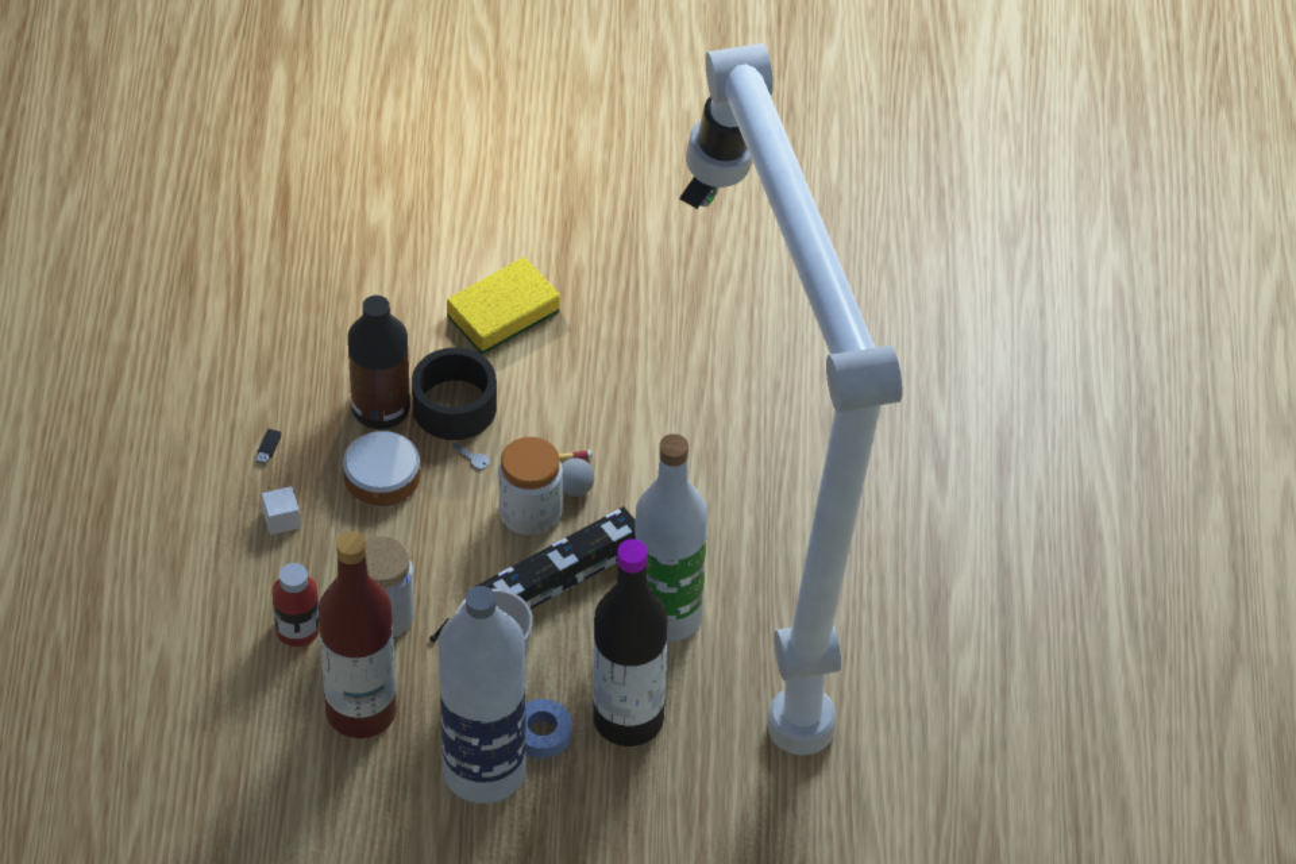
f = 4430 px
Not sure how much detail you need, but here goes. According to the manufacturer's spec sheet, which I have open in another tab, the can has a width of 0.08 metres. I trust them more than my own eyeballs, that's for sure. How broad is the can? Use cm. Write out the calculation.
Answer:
True span = 8.0 cm (given)
There's nothing to calculate: the width is 8.0 cm.
